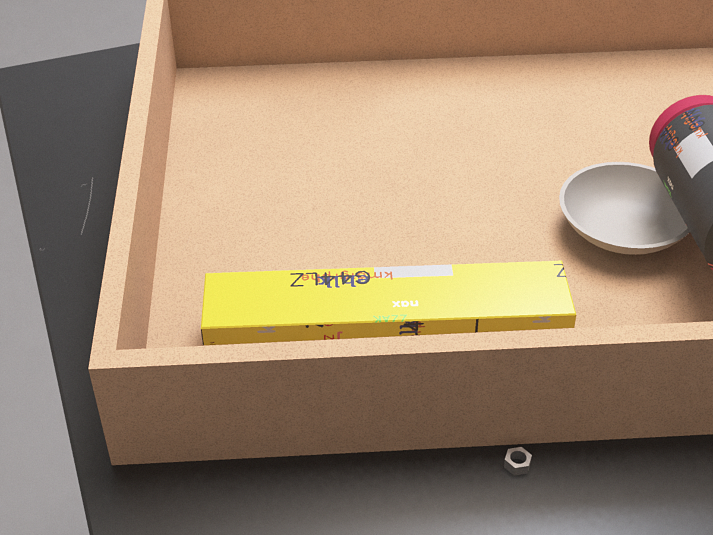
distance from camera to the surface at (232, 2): 859 mm
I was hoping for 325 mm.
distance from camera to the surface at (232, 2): 859 mm
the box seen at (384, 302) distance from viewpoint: 641 mm
